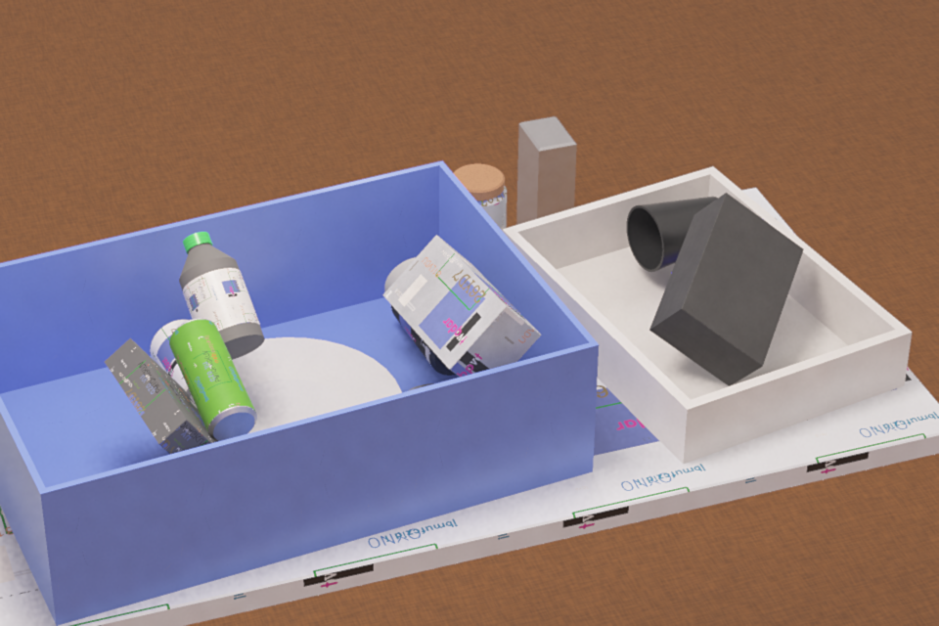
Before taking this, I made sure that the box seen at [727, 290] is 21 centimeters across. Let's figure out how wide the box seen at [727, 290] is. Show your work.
Real size ≈ 21.0 cm (from the question)
So the width is 21.0 cm.
